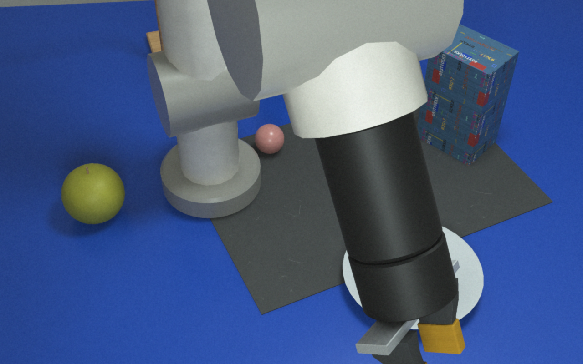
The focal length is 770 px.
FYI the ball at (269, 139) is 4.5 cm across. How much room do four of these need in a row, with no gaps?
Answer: 18 cm.
